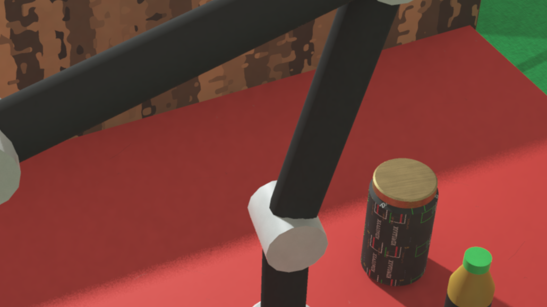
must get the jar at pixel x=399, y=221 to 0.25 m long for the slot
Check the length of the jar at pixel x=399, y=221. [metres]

0.16 m.

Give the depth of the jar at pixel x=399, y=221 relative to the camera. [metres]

1.31 m.

